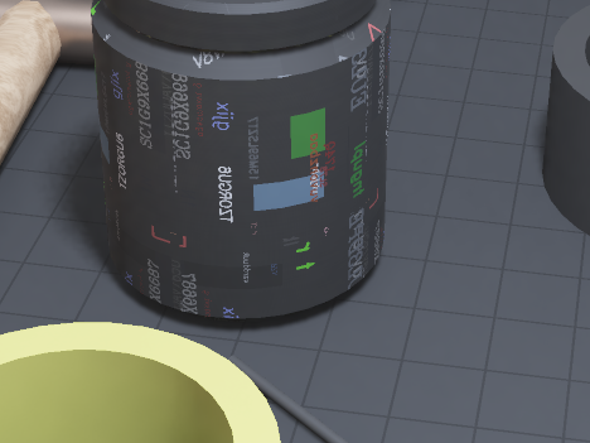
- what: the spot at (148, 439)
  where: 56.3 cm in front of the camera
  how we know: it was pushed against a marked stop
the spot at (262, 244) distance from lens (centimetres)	62.6
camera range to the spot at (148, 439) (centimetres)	56.3
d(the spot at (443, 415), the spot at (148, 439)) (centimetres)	11.3
